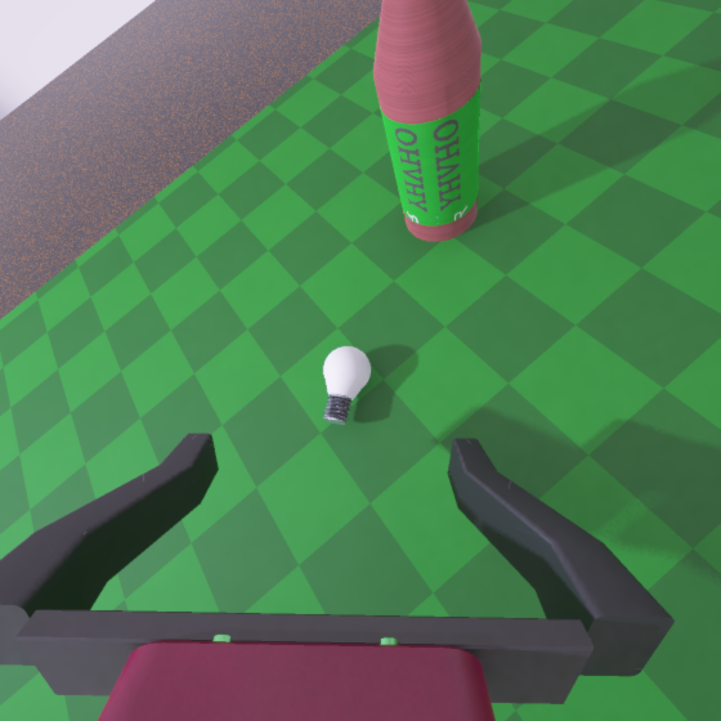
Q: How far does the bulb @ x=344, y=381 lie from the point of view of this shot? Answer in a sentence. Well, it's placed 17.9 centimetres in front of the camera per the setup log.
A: No need to estimate: it's 17.9 centimetres.
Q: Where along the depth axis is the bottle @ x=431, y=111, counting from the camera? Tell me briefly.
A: 14.9 centimetres.
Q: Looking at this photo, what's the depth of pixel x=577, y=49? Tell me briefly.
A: 25 centimetres from the camera.
